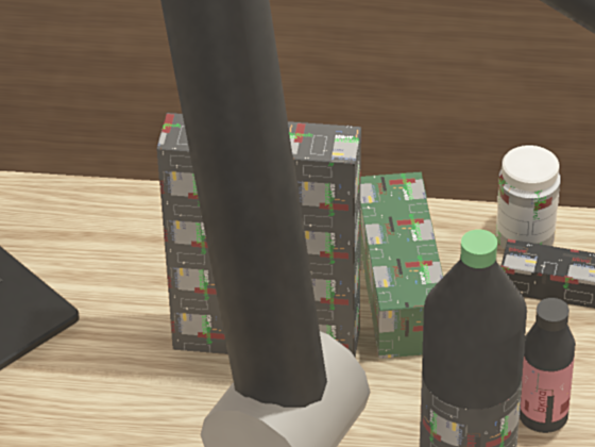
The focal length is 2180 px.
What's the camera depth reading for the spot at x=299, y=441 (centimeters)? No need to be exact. approximately 182 centimetres
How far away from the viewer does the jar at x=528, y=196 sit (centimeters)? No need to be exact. approximately 217 centimetres
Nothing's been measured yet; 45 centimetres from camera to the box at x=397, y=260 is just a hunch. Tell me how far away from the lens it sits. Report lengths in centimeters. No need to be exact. approximately 213 centimetres
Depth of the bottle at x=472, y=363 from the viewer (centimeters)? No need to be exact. approximately 183 centimetres
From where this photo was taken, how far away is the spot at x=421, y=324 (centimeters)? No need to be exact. approximately 210 centimetres
